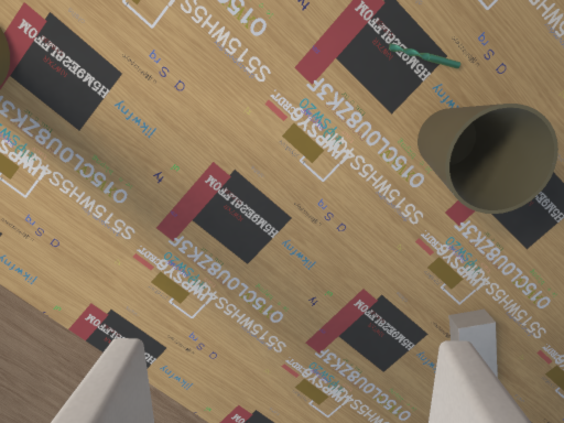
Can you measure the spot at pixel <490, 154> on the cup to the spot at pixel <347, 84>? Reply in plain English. About 15.5 cm, straight-line.
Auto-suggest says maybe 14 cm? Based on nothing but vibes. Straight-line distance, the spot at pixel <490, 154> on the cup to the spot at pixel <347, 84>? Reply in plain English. 15.5 cm or so.
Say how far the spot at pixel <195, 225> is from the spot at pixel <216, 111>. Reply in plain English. Roughly 12.5 cm in a straight line.
